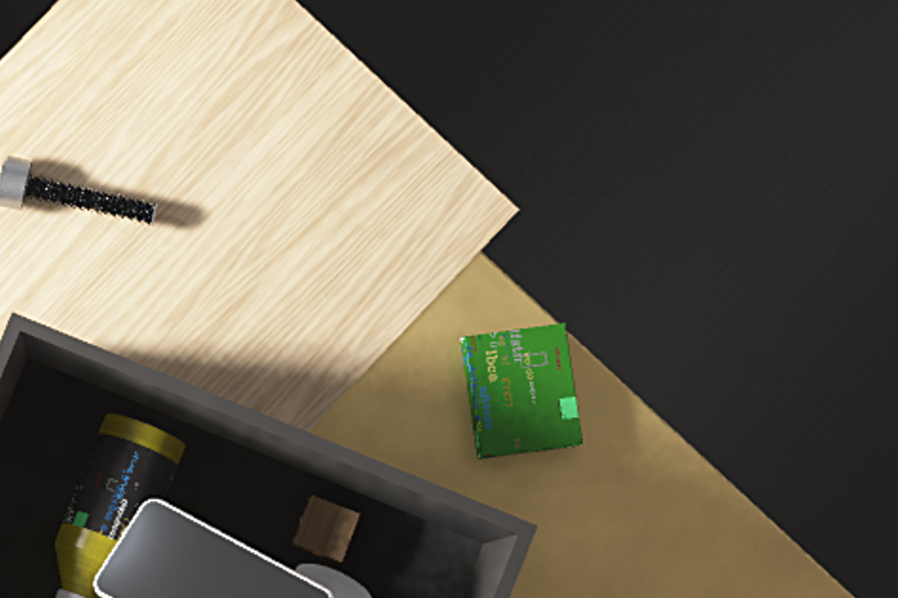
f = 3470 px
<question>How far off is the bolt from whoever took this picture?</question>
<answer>2.54 m</answer>
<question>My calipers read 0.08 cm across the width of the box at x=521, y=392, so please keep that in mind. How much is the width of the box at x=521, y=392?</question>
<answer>That 0.08 cm doesn't fit this picture. I'd estimate 0.08 m.</answer>
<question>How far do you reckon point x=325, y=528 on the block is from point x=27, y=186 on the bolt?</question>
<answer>0.33 m</answer>
